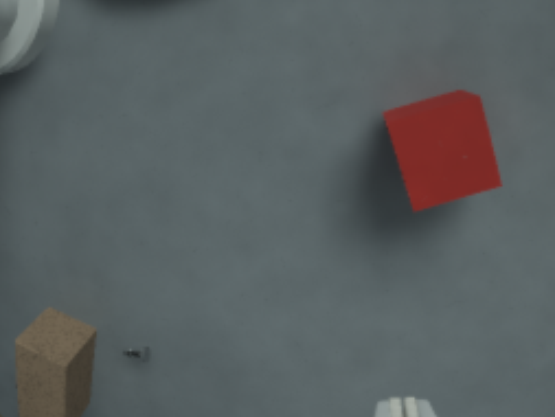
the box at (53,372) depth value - 30.4 centimeters
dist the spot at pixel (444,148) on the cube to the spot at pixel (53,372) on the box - 29.2 centimeters
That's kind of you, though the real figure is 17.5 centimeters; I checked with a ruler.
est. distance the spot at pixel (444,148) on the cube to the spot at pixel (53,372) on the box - 17.5 centimeters
